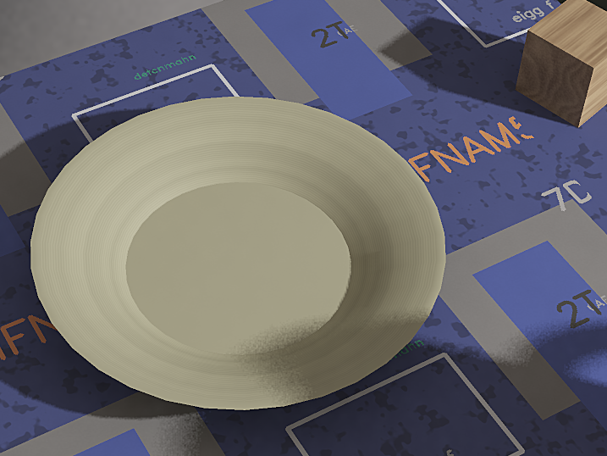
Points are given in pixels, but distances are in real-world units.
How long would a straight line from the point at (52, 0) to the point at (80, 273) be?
16.3 cm
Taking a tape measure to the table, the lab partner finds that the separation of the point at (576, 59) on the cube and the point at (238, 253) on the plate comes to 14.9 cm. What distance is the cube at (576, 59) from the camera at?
51 cm
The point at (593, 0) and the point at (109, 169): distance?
62.4 cm
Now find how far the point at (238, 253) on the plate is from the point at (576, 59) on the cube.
14.9 cm
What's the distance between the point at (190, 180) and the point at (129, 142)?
2.6 cm
